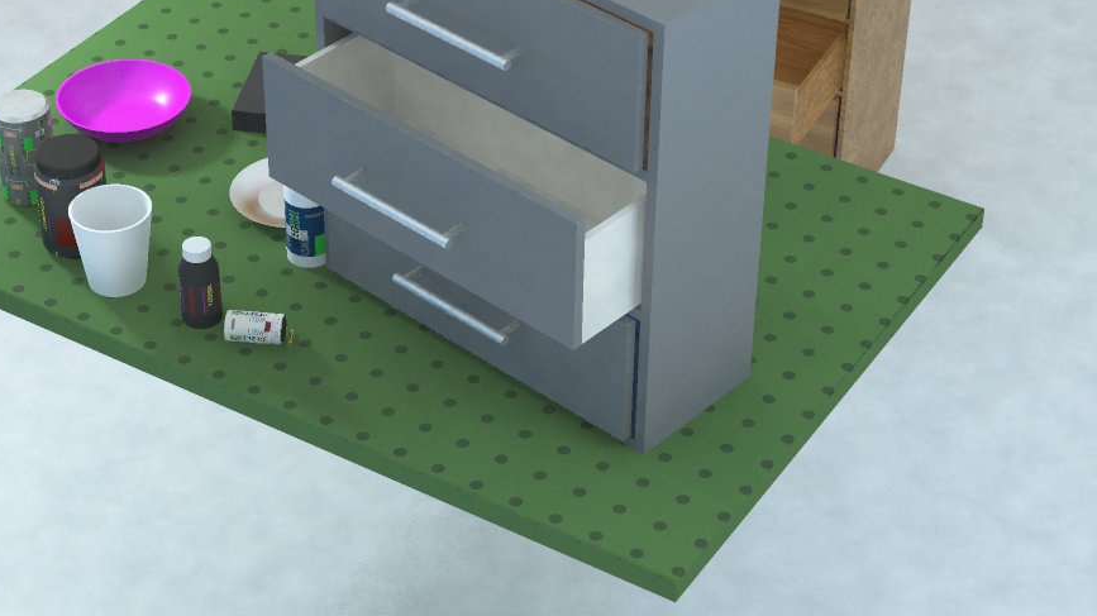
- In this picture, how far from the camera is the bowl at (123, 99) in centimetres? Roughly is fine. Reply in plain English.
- Close to 310 cm.
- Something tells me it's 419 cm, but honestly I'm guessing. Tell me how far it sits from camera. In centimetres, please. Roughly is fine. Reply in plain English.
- 310 cm, roughly.
